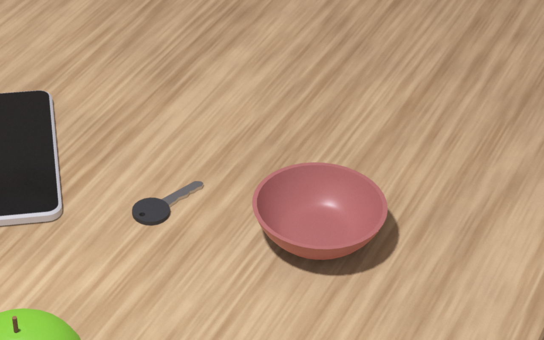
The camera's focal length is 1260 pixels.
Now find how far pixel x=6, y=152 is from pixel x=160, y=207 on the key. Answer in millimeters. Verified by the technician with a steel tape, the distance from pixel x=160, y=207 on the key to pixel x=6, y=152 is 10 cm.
100
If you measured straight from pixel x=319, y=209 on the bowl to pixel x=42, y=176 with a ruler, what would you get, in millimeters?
158
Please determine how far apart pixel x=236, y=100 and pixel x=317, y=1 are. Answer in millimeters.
135
